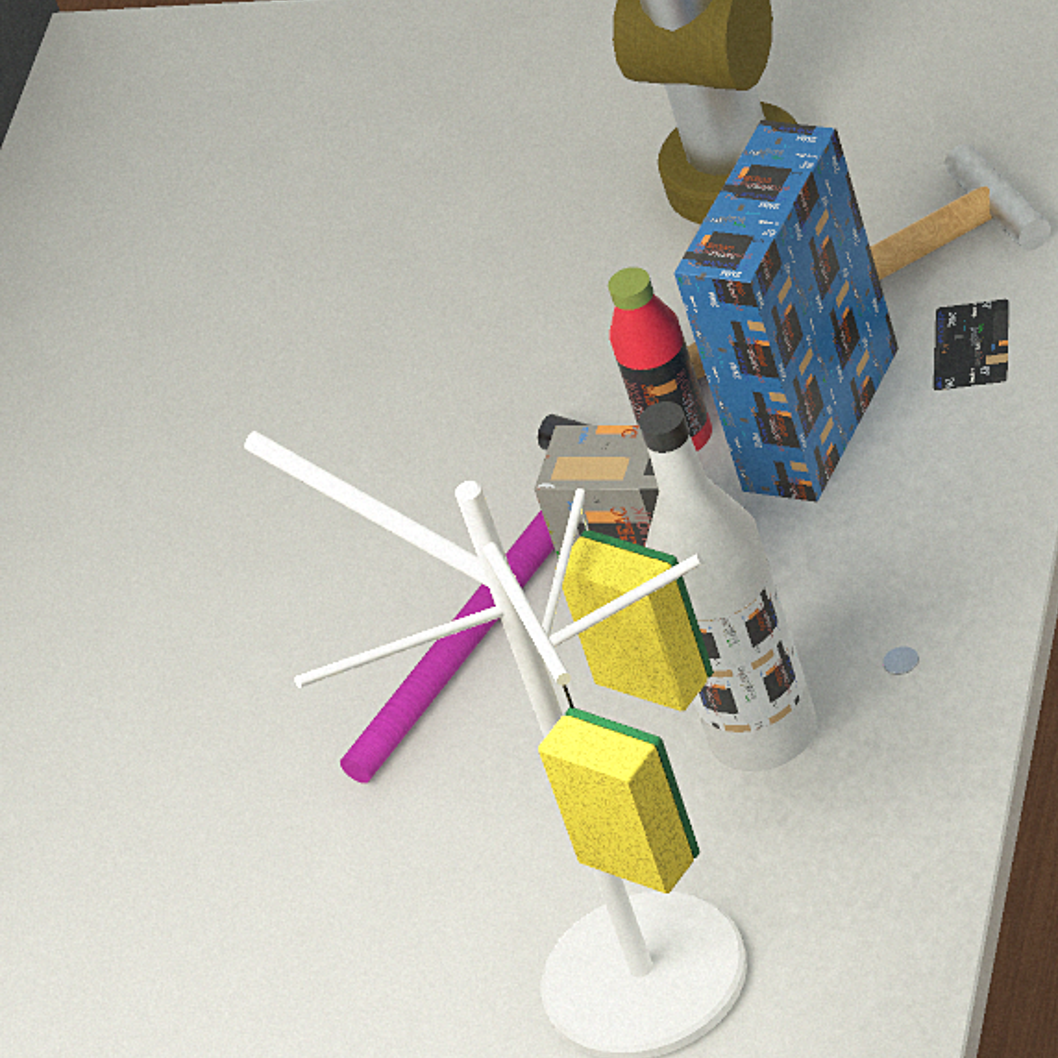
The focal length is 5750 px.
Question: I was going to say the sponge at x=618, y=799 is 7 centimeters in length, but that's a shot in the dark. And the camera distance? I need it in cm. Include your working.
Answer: Actual size ≈ 11.5 cm
Opposite edges: (589, 712), (648, 887)
Apparent size = √((648 − 589)² + (887 − 712)²) = 185 px
Depth = focal length × actual size ÷ apparent size = 5750 × 11.5 ÷ 185 = 357.4 cm
